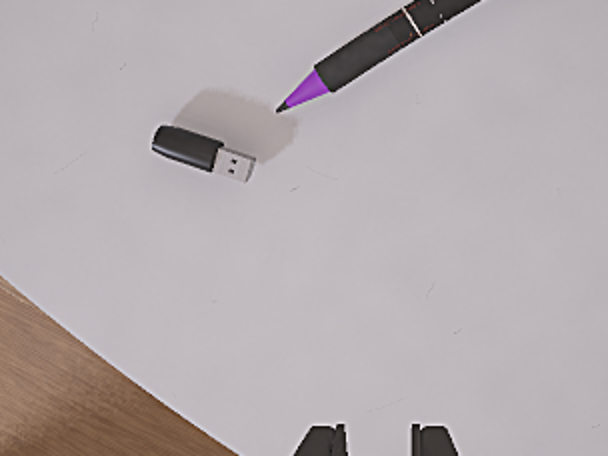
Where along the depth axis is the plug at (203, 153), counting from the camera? 204 millimetres.
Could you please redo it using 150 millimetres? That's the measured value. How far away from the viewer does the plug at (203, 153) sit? 150 millimetres.
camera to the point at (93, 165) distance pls 165 millimetres.
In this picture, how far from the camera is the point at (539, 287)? 155 millimetres.
